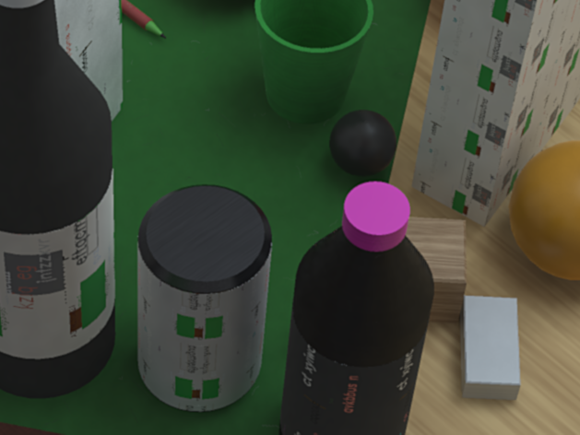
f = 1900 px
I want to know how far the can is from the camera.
Measured from the camera, the can is 36.5 in away.
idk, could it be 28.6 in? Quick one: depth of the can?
The camera is separated from the can by 36.5 in.
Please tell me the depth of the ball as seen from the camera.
Relative to the camera, the ball sits at a depth of 43.5 in.
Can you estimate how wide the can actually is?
In reality, the can is 2.5 in wide.
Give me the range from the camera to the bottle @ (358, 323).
The camera is separated from the bottle @ (358, 323) by 34.9 in.
